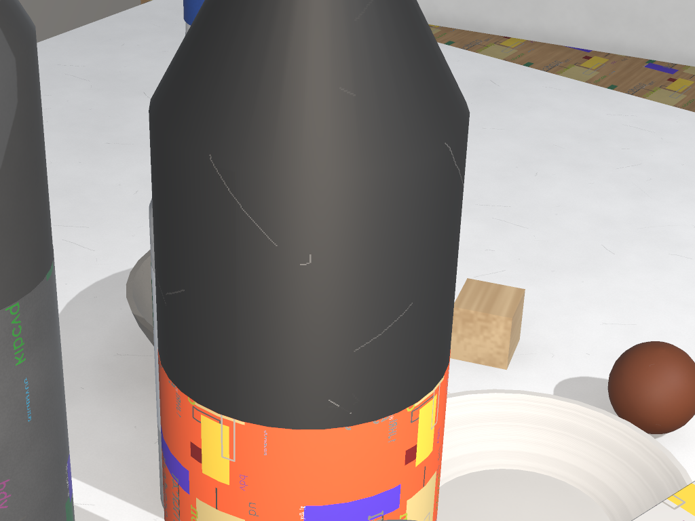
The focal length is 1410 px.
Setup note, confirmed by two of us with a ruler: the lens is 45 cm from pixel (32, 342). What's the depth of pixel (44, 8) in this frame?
117.6 cm

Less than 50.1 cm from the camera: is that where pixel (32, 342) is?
Yes

